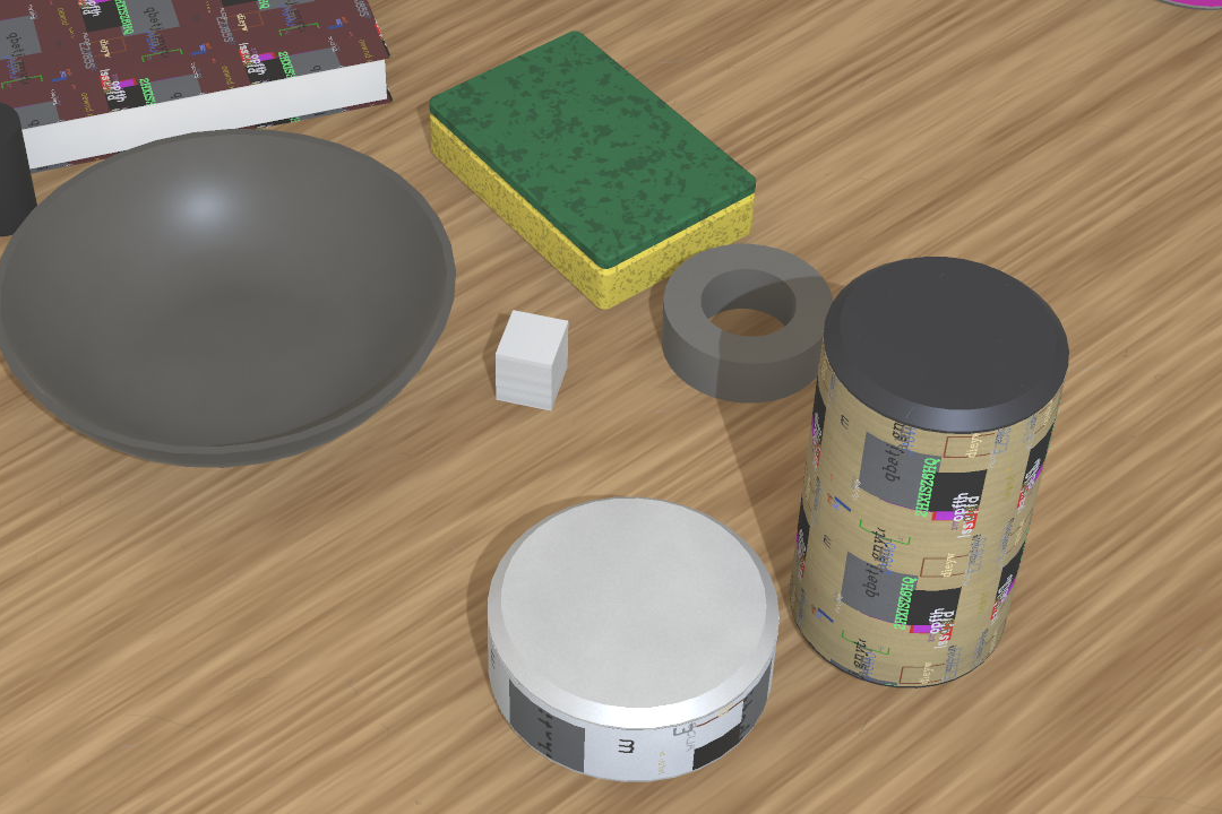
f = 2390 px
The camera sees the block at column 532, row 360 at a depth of 30.5 in.
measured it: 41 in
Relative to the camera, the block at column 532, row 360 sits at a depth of 41 in.
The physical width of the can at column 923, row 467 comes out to 3.4 in.
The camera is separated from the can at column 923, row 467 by 33.6 in.
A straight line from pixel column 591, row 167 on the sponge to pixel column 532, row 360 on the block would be 4.8 in long.
